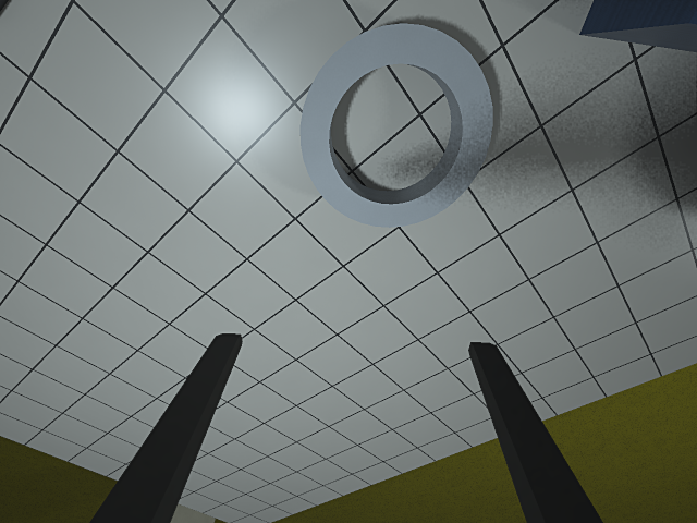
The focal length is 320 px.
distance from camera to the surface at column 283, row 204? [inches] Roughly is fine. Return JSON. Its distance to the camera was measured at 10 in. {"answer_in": 10}
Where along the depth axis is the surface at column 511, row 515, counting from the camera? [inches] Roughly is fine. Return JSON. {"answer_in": 92}
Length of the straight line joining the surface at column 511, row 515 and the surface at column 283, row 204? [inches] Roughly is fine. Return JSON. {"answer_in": 122}
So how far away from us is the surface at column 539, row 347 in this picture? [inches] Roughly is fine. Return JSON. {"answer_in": 13}
